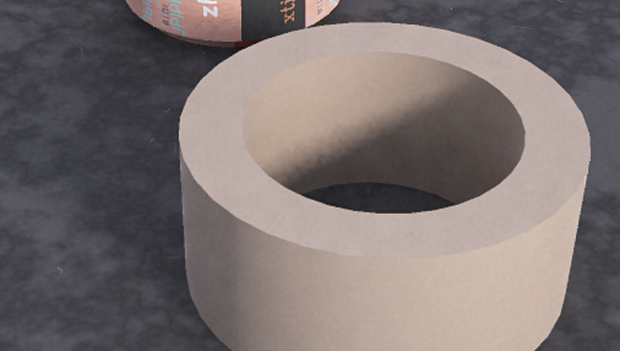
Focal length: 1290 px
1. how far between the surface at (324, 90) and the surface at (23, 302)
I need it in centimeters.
10.7 centimeters
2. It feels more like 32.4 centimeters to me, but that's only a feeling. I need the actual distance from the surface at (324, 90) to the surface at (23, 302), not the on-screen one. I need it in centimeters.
10.7 centimeters
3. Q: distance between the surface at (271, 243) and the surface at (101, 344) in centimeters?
6.6 centimeters
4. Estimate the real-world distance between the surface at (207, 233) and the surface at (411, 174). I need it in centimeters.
9.3 centimeters
